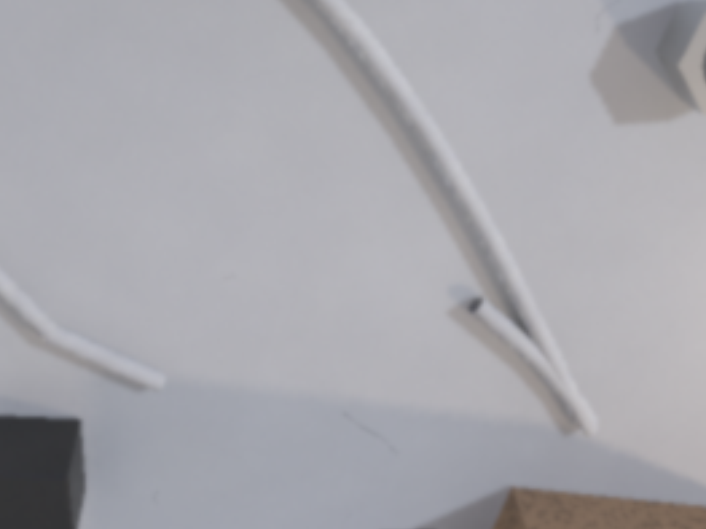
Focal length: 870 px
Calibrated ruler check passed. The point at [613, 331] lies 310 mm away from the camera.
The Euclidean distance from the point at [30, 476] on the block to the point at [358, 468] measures 124 mm.
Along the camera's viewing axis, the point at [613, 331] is 310 mm out.
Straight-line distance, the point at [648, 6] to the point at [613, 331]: 117 mm.
